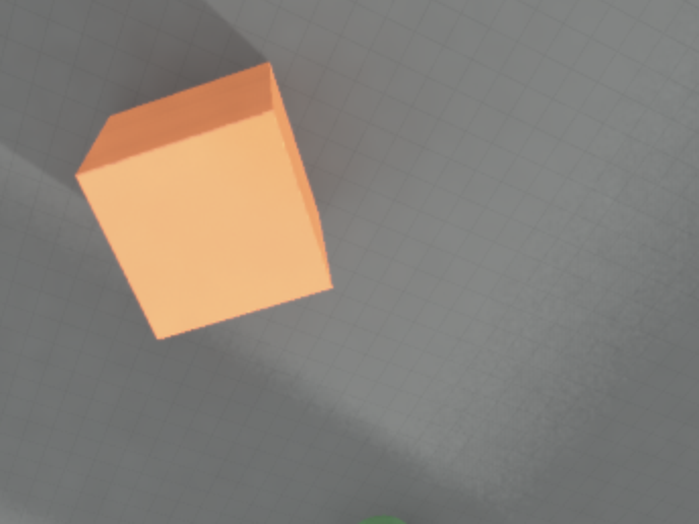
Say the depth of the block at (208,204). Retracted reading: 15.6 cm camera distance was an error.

Roughly 18.3 cm from the viewpoint.

